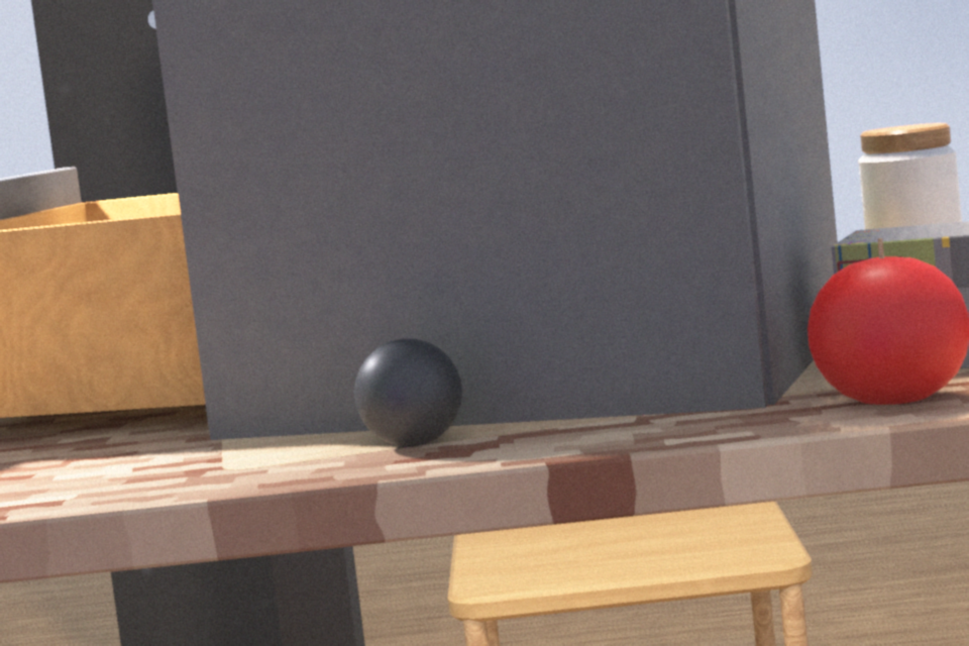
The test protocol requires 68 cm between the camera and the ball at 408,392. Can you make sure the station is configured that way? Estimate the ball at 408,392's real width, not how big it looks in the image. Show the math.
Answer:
Depth ~ 108.7 cm
Endpoints: (354, 392), (461, 392)
Span in the image = 461 - 354 = 107 px
Focal length ~ 2090 px
Physical span = depth * span in the image / focal length = 108.7 * 107 / 2090 = 5.6 cm
